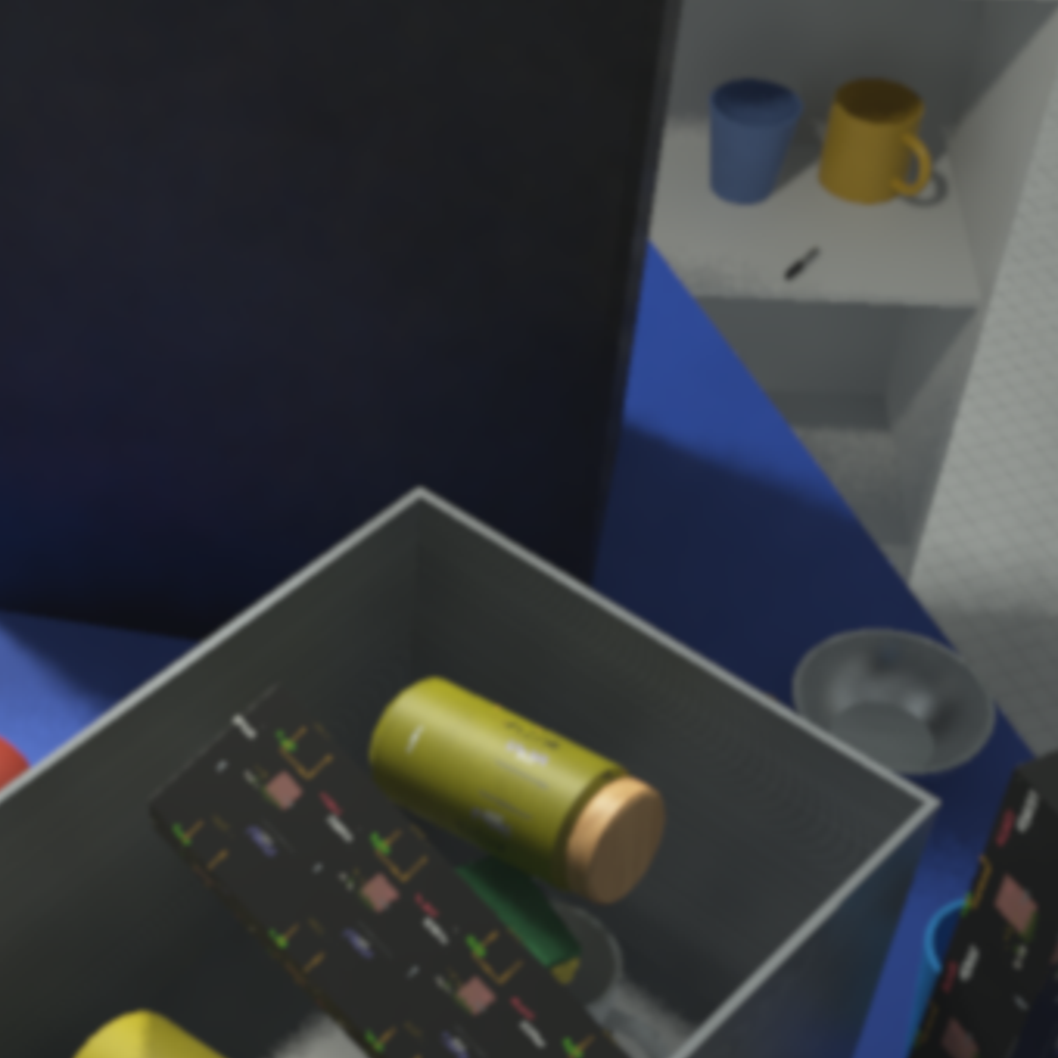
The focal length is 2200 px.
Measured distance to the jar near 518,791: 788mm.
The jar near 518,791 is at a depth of 788mm.
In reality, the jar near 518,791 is 47mm wide.
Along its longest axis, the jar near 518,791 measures 112mm.
